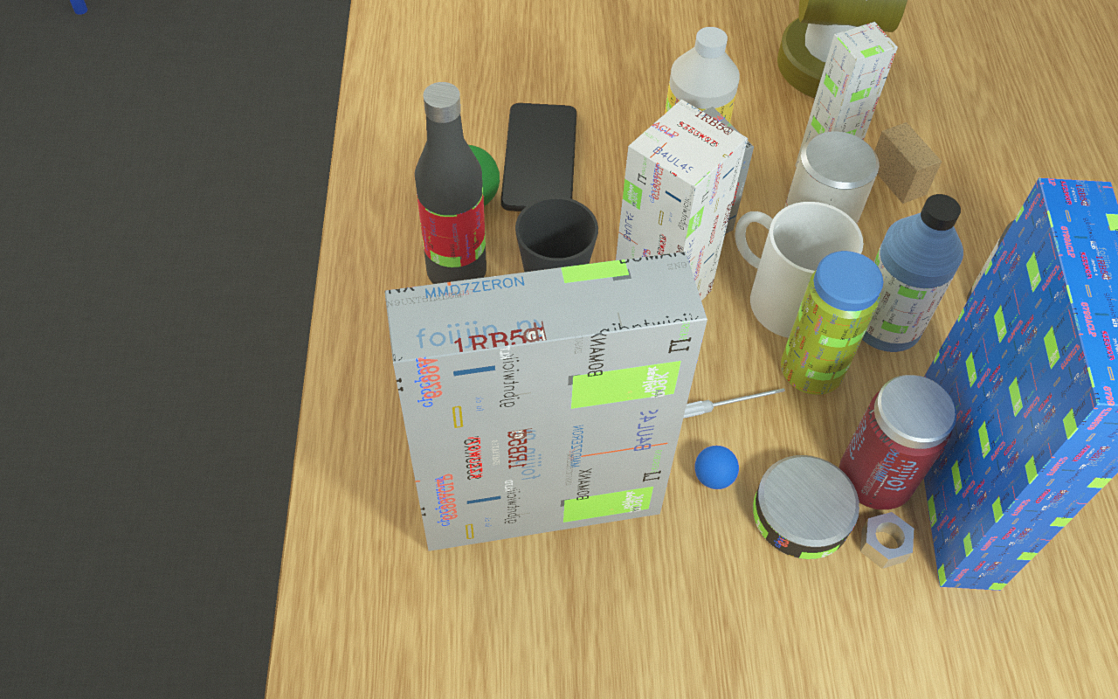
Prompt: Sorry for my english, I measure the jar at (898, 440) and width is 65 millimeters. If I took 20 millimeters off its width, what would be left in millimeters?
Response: 45 millimeters.

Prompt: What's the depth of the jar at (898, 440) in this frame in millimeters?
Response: 843 millimeters.

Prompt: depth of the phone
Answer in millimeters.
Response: 1145 millimeters.

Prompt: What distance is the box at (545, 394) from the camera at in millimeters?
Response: 726 millimeters.

